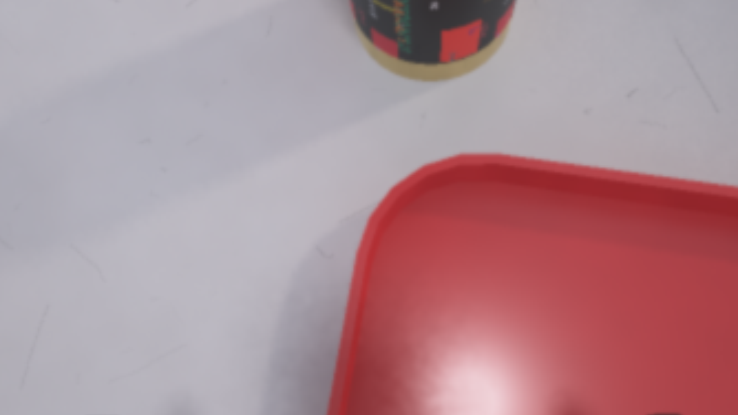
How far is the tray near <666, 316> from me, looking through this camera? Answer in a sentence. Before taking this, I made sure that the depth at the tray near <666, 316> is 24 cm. It's 24 cm.
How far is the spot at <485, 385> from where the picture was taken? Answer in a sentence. That's 23.9 cm.
